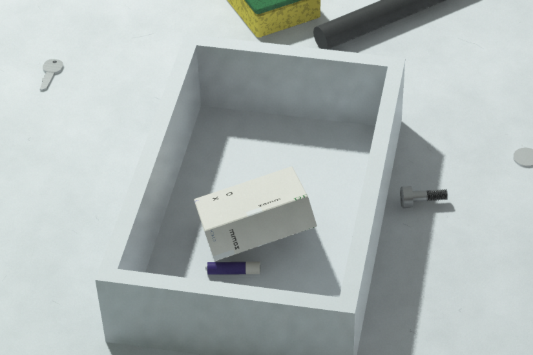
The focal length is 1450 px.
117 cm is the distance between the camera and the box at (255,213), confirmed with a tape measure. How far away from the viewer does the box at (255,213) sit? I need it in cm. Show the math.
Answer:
Distance ≈ 117.0 cm (given)
No estimate is needed, so the answer is 117.0 cm.
